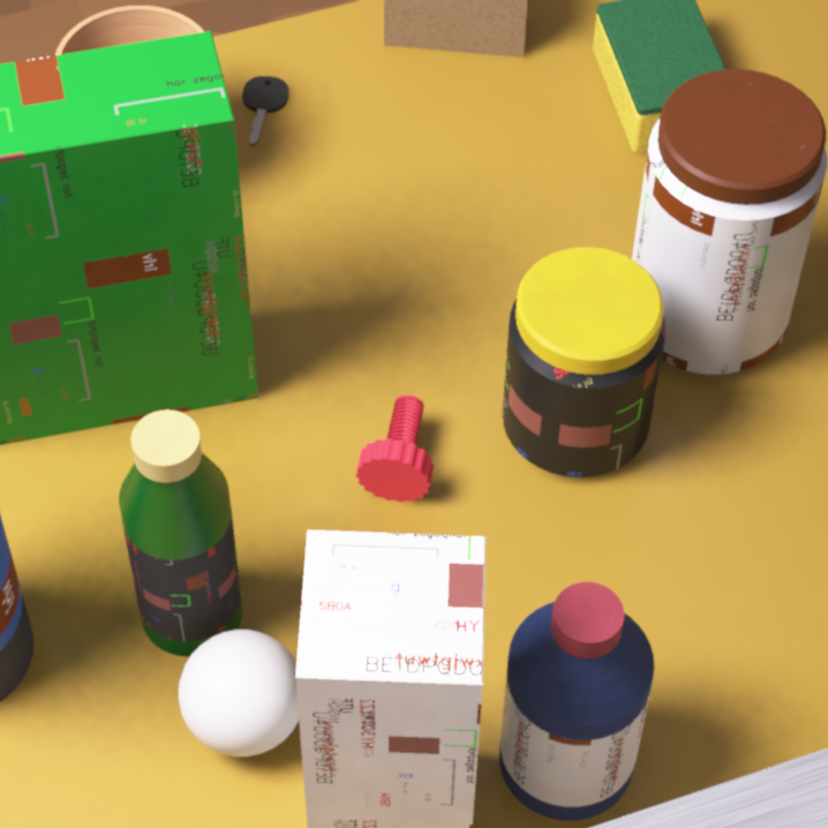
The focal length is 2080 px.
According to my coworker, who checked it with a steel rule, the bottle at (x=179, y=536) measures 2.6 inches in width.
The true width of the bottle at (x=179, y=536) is 2.6 inches.
